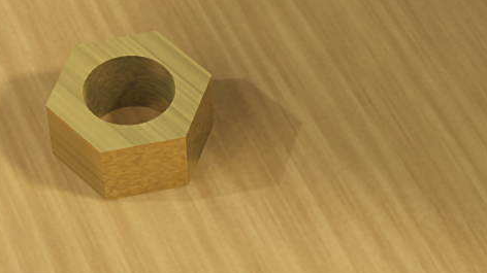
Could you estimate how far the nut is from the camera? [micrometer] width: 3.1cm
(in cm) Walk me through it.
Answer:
Physical size = 3.1 cm (your figure)
Edges: (49, 130), (212, 101)
Apparent size = √((212 − 49)² + (130 − 101)²) = 166 px
Focal length ≈ 1850 px
Distance from the camera = focal length × physical size ÷ apparent size = 1850 × 3.1 ÷ 166 = 34.5 cm
